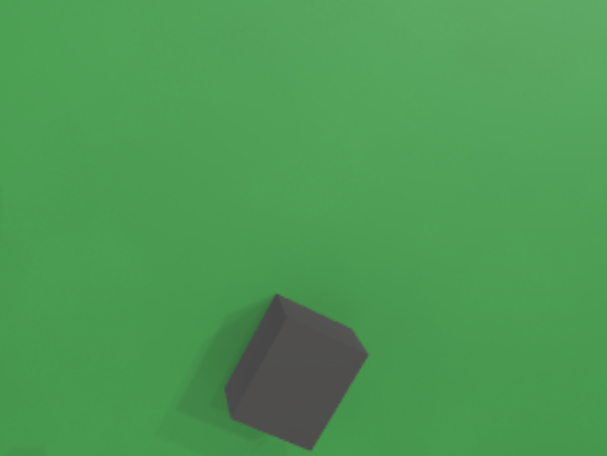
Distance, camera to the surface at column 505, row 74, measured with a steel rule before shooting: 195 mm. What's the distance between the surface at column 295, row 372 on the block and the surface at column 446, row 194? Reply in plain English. It comes to 58 mm.
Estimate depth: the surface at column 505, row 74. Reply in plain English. No need to estimate: it's 195 mm.
